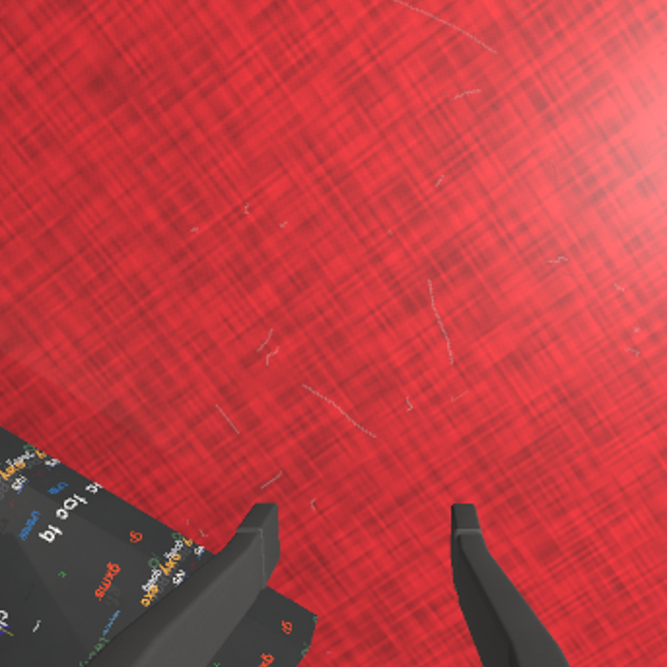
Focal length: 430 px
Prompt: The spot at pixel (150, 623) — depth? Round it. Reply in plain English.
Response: That's 12 centimetres.

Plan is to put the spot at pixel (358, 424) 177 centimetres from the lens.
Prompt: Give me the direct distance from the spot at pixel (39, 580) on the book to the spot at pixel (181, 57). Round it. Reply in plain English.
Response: Around 19 centimetres, point to point.

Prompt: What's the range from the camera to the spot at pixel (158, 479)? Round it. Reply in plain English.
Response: It's roughly 18 centimetres from the lens.

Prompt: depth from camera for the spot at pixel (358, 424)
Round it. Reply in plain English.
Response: The spot at pixel (358, 424) sits about 16 centimetres away.

